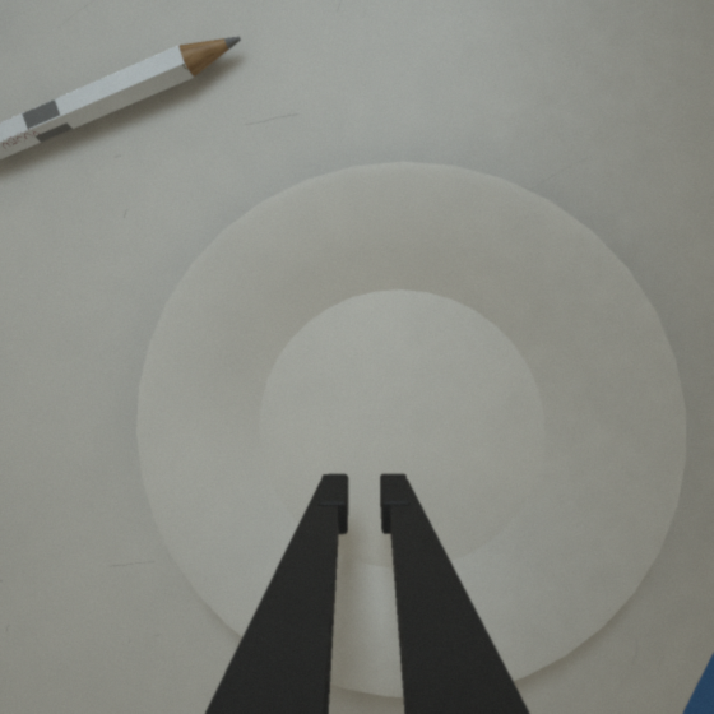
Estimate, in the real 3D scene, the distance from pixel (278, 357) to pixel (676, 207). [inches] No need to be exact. 5 in.
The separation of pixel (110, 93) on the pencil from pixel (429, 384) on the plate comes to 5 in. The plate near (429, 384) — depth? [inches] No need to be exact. 7 in.
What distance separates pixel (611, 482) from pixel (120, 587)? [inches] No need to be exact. 6 in.
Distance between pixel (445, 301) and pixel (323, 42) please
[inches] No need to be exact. 3 in.
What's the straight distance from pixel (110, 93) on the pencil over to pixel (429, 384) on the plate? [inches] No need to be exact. 5 in.
